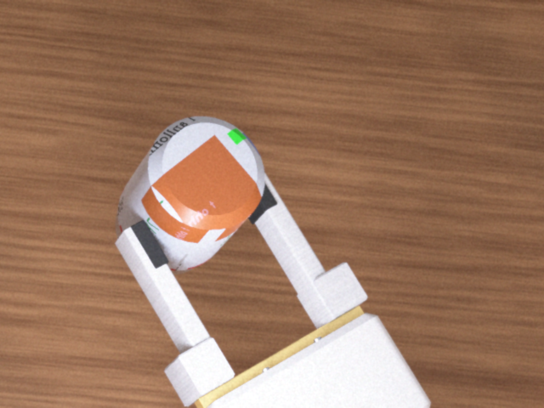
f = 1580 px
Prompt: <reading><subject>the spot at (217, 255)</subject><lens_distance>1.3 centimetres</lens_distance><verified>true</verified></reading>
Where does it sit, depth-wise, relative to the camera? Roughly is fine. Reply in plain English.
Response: It looks closer to 108 centimetres, so I'd double-check that 1.3 centimetres.

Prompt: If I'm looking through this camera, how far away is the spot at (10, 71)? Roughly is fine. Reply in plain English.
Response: Roughly 111 centimetres.

